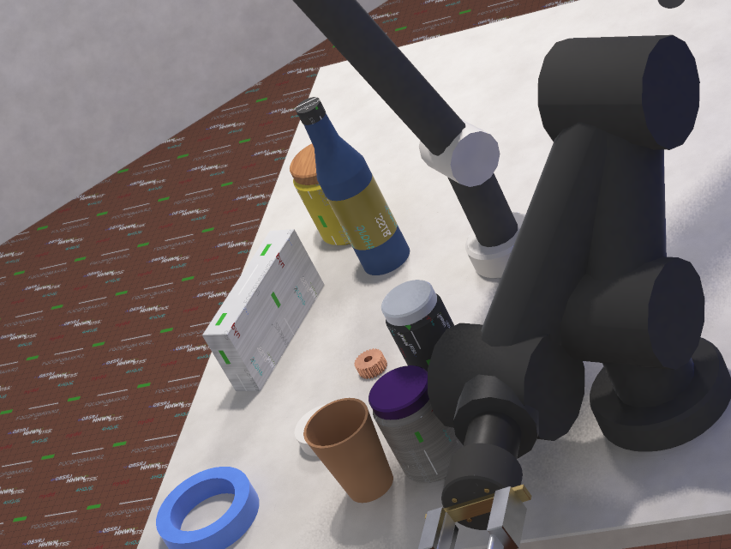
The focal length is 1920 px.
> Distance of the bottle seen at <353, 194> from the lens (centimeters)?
221
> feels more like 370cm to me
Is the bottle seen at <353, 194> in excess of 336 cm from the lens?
No
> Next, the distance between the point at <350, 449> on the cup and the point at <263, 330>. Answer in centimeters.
32
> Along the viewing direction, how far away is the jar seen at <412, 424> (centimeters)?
190
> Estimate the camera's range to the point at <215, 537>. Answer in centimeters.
199
